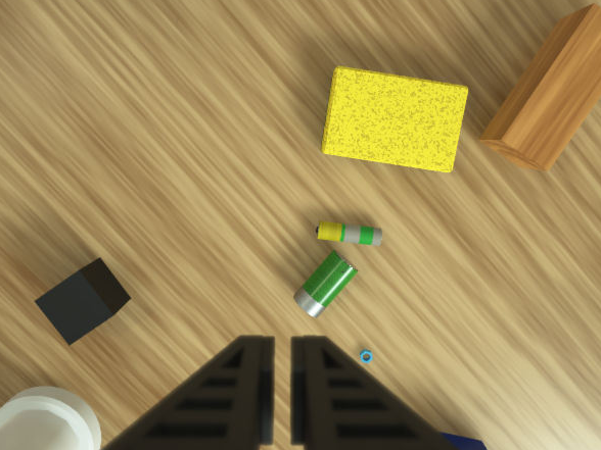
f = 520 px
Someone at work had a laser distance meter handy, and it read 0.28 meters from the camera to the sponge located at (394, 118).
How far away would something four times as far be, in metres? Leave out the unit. 1.12
